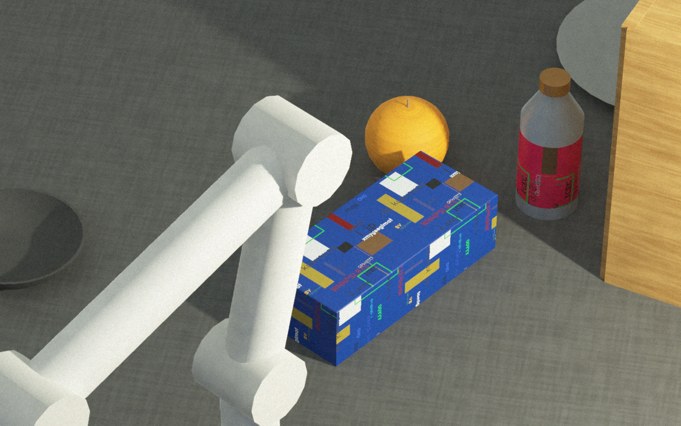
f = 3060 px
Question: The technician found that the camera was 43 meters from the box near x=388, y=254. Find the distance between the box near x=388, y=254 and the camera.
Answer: That 43 meters doesn't fit this picture. I'd estimate 2.87 meters.

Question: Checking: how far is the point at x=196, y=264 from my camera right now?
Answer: Approximately 2.4 meters.

